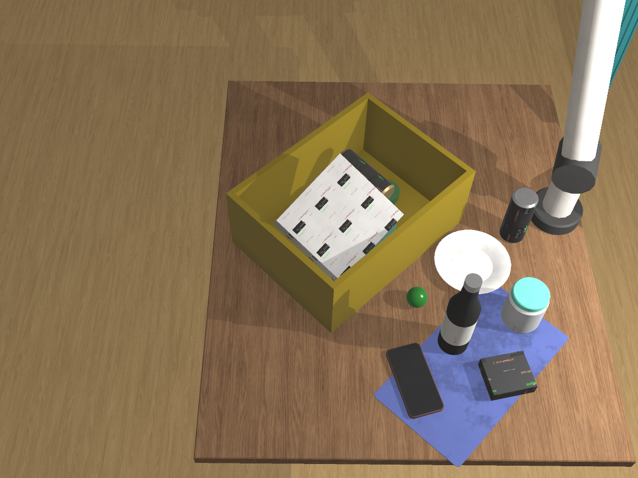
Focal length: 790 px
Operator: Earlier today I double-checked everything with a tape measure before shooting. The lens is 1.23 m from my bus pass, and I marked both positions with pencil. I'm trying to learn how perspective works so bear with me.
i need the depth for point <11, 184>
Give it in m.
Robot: 2.95 m.
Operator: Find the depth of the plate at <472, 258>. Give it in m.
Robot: 1.67 m.
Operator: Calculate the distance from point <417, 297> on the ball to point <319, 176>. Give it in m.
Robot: 0.31 m.
